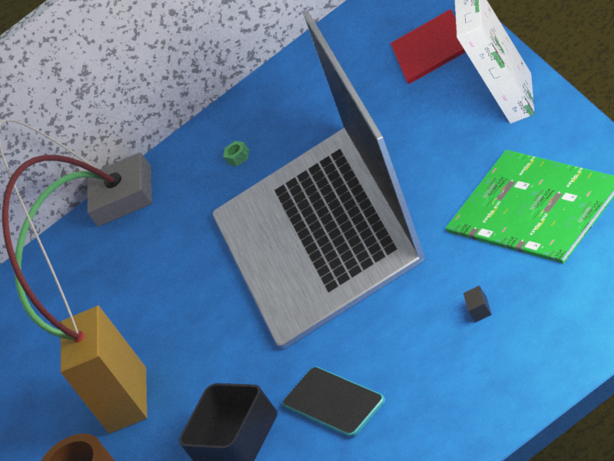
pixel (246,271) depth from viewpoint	479 centimetres.
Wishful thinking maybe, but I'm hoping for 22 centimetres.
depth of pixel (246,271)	479 centimetres.
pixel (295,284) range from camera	472 centimetres.
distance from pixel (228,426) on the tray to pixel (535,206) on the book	51 centimetres.
